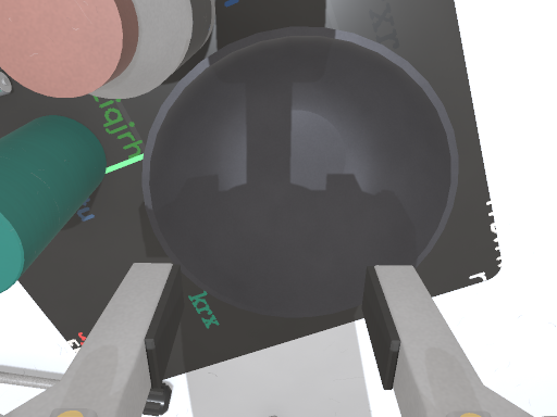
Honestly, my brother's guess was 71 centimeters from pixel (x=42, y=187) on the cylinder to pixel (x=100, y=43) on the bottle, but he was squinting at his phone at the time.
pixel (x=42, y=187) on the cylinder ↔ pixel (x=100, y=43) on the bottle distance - 9.1 centimeters
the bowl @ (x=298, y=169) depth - 22.4 centimeters
